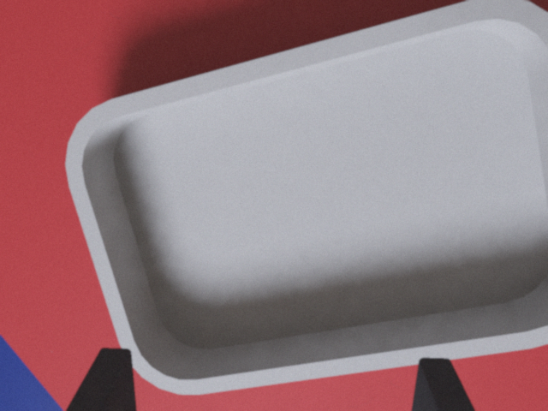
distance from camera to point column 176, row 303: 22.9 cm
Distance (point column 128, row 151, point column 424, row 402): 16.4 cm
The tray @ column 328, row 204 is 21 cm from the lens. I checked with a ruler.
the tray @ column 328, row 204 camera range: 21 cm
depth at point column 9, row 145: 23.1 cm
